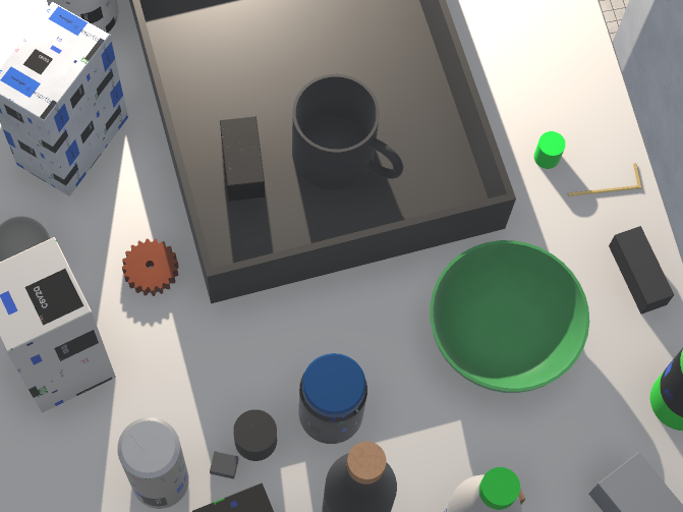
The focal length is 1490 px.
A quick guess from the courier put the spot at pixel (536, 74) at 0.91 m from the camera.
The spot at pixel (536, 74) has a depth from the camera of 1.54 m.
